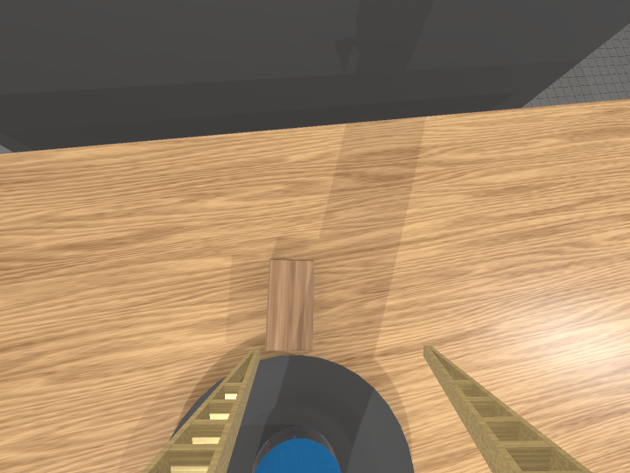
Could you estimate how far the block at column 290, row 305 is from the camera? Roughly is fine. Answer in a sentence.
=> In camera coordinates, the block at column 290, row 305 has a depth of 30 centimeters.
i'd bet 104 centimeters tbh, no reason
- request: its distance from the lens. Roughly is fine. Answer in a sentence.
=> The z-distance from the camera to the block at column 290, row 305 is 30 centimeters.
